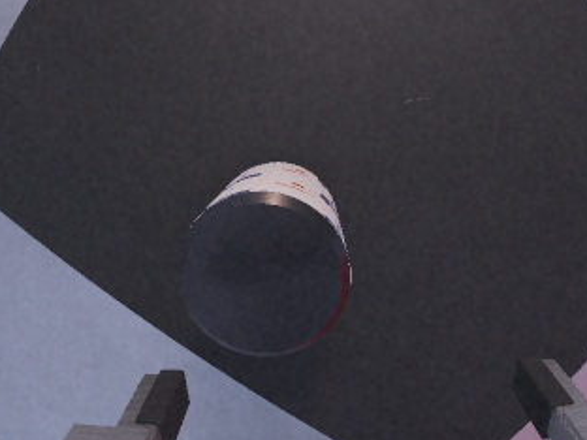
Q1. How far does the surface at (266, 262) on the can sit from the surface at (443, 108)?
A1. Around 0.161 metres.

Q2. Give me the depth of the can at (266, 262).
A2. Around 0.2 metres.

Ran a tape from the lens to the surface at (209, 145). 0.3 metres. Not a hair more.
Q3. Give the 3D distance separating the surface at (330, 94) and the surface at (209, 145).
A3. Around 0.079 metres.

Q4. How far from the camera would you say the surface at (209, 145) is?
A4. 0.3 metres.

